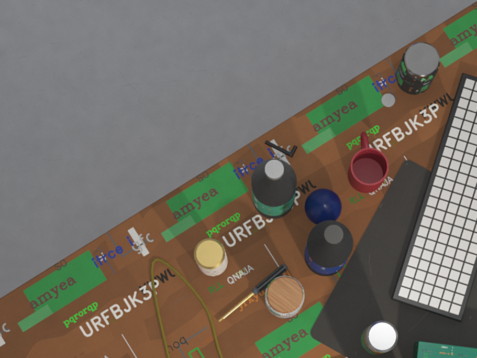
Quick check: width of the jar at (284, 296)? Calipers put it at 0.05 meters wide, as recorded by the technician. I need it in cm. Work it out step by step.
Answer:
Real size = 5.0 cm (from the question)
There's nothing to calculate: the width is 5.0 cm.
